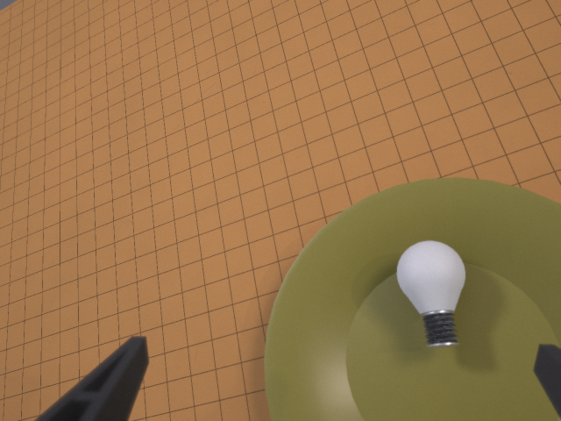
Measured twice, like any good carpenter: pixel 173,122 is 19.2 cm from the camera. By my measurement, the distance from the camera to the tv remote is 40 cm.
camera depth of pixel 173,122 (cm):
19.2
